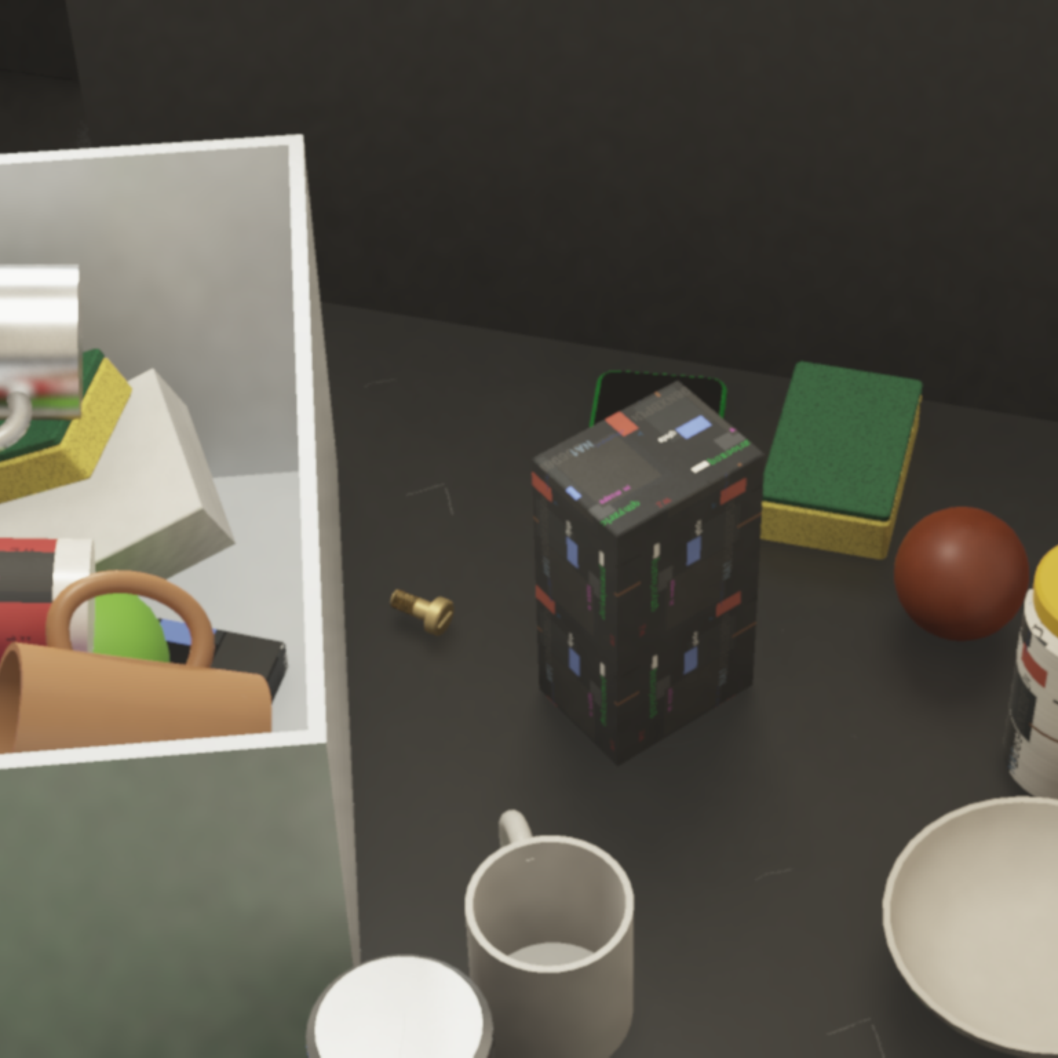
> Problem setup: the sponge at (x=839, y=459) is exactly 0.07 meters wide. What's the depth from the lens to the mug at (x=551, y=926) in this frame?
1.2 meters.
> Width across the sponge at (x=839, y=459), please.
0.07 meters.
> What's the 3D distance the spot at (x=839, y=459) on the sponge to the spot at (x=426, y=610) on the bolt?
0.23 meters.
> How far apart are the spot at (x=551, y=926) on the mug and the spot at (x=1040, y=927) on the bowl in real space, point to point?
0.22 meters.
